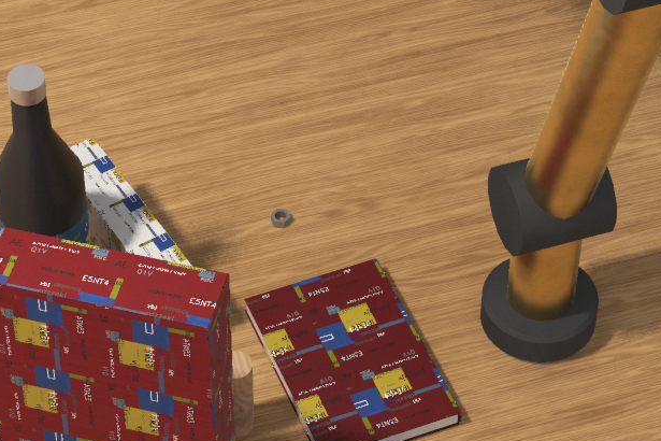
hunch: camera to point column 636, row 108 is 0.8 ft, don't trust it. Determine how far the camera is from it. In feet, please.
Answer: approx. 7.7 ft
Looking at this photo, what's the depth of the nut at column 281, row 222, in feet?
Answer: approx. 7.3 ft
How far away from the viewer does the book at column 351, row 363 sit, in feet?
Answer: approx. 6.9 ft
